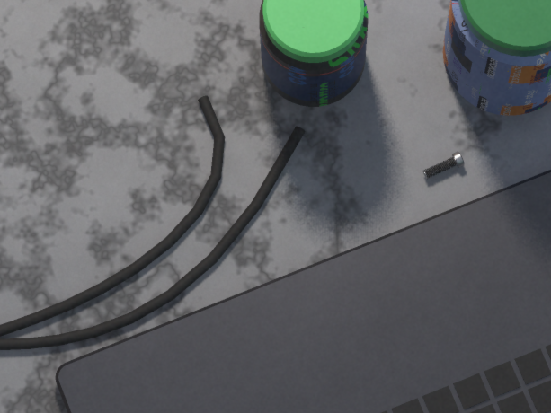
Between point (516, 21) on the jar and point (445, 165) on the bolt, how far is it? Approximately 14 cm.
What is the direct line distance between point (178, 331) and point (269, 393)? roughly 6 cm
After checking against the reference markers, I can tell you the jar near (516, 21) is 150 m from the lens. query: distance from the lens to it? It looks closer to 151 cm, so I'd double-check that 150 m.
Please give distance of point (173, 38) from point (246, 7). Looks like 5 cm.
